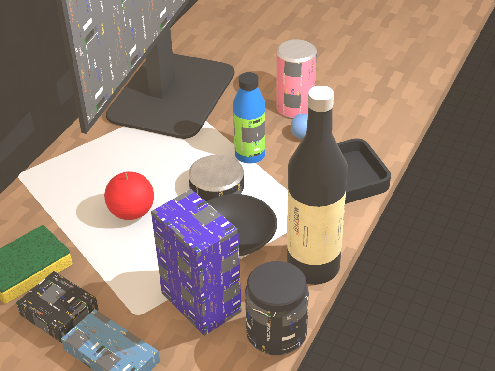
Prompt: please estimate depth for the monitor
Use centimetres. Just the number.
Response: 128.3

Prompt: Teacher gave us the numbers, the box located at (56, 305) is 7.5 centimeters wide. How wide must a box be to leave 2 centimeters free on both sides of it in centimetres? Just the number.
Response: 11.5

